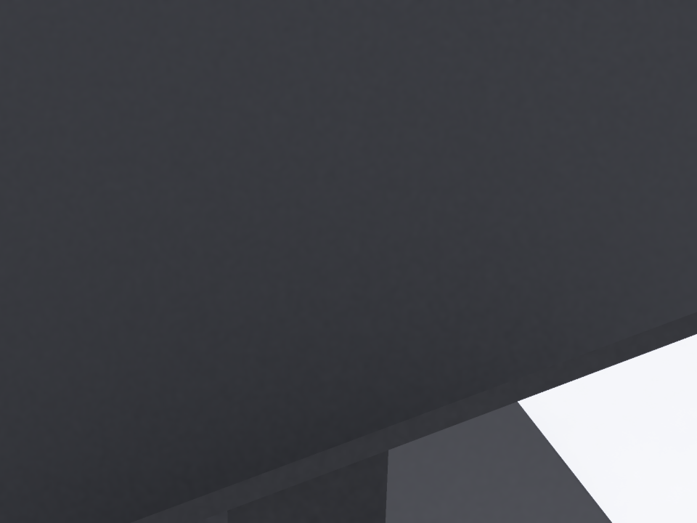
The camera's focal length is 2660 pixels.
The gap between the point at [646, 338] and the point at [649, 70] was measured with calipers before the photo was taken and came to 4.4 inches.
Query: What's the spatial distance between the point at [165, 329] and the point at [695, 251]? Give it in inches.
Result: 7.1 inches
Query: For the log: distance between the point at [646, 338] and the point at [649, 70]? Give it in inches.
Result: 4.4 inches
